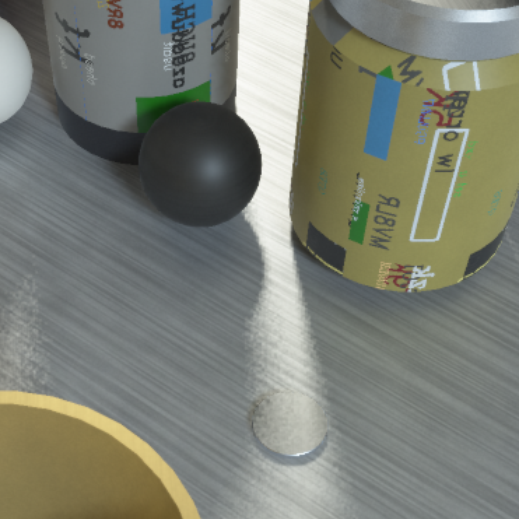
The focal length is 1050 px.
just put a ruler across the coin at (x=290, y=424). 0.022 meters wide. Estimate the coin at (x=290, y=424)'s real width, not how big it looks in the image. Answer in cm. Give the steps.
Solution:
Real span = 2.2 cm (your figure)
Answer: 2.2 cm
